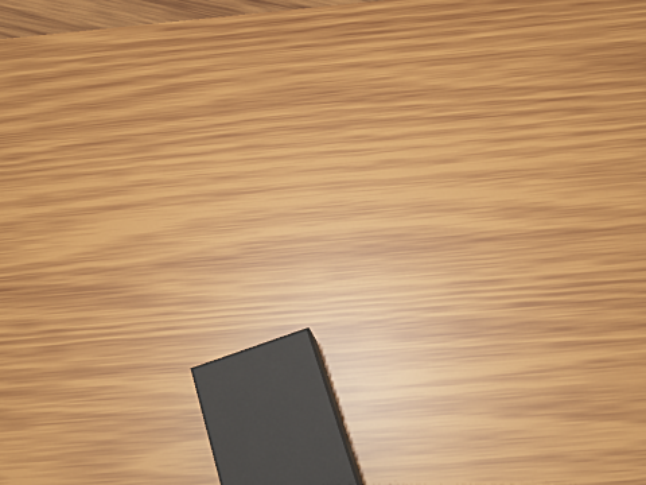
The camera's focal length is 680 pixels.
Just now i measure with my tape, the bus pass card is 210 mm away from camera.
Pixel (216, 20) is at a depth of 252 mm.
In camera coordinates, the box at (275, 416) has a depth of 184 mm.
